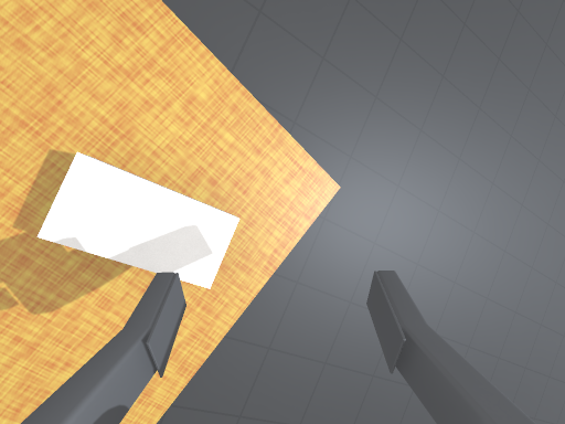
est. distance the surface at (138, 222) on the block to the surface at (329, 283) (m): 0.159
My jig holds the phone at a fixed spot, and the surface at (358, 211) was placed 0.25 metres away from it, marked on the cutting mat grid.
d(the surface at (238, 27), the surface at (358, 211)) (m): 0.172
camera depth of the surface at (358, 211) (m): 0.25
